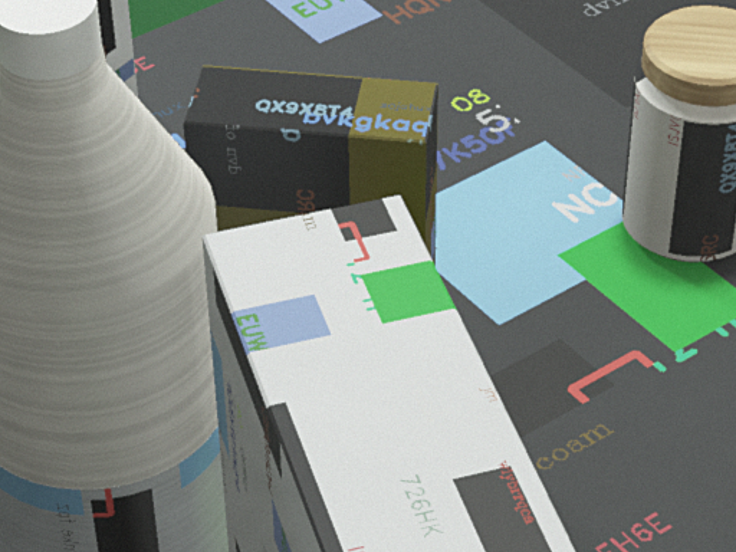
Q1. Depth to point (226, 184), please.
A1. Approximately 81.7 cm

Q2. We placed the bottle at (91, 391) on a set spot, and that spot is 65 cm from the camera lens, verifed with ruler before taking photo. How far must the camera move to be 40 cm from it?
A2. 25 cm

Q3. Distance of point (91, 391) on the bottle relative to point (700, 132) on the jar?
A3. Approximately 37.9 cm

